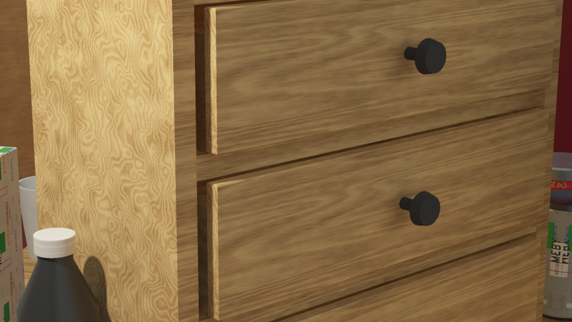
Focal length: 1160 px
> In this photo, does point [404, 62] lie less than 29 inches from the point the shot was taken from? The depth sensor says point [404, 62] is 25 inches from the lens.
Yes
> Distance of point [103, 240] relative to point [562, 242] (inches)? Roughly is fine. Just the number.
14
